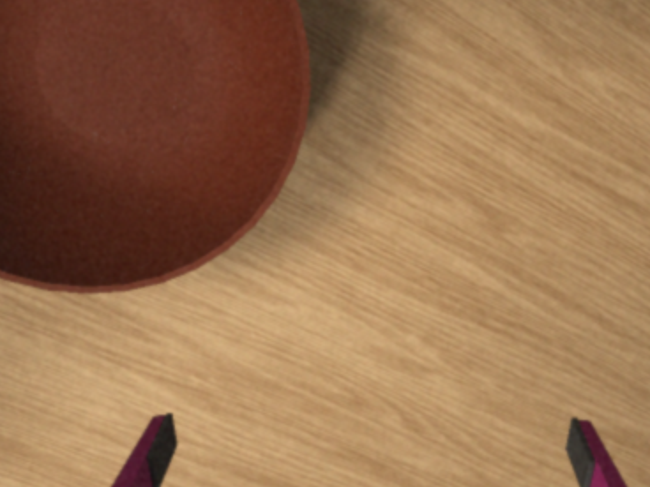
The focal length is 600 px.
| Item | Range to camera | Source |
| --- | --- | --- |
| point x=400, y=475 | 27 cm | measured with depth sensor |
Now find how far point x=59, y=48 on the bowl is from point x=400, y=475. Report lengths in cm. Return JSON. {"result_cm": 22}
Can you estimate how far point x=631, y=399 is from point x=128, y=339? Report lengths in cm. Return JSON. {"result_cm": 22}
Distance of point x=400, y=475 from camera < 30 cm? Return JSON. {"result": true}
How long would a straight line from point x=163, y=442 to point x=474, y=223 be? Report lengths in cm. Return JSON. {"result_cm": 16}
